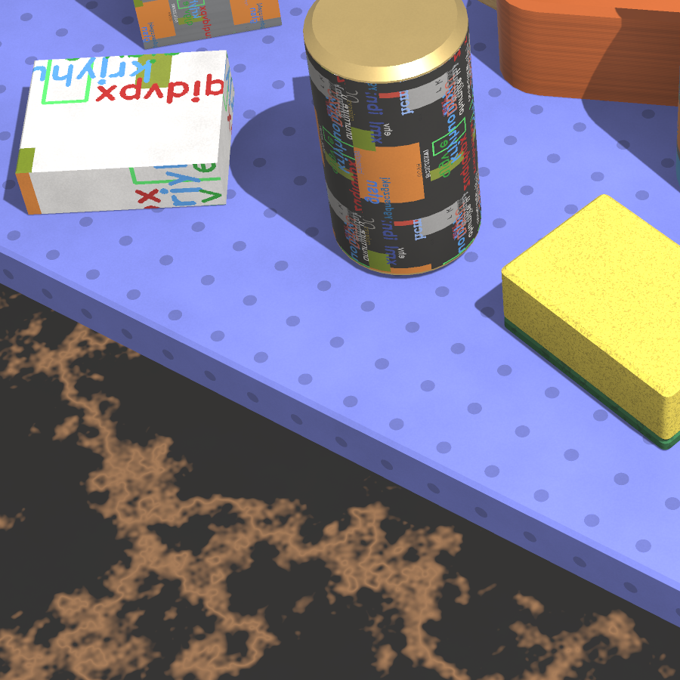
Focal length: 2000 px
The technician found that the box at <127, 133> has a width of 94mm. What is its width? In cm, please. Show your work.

True size = 9.4 cm (from the question)
There's nothing to calculate: the width is 9.4 cm.
